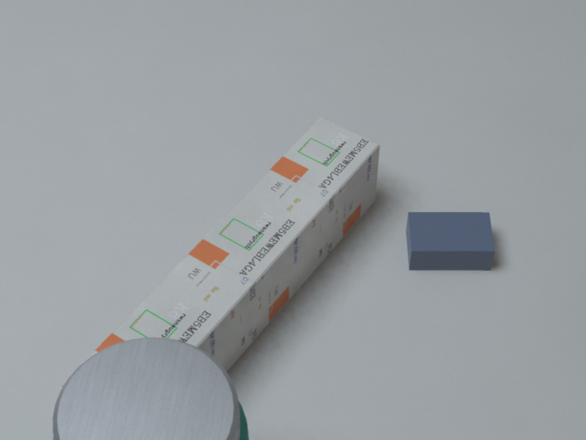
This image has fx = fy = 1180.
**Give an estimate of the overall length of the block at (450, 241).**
around 0.04 m

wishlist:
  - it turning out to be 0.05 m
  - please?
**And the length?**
around 0.04 m

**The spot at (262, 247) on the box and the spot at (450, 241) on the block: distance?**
around 0.1 m

